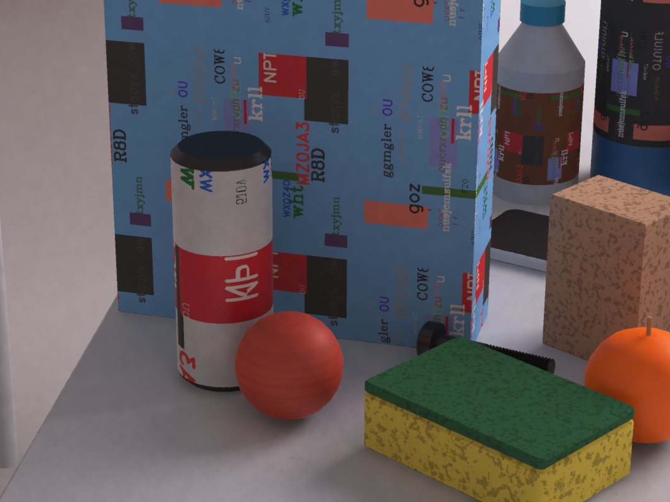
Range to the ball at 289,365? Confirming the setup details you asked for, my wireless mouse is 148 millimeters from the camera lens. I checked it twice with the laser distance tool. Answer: 920 millimeters
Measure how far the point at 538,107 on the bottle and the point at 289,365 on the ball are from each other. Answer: 362 millimeters
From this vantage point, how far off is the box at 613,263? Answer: 984 millimeters
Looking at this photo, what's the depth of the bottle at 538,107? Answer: 1206 millimeters
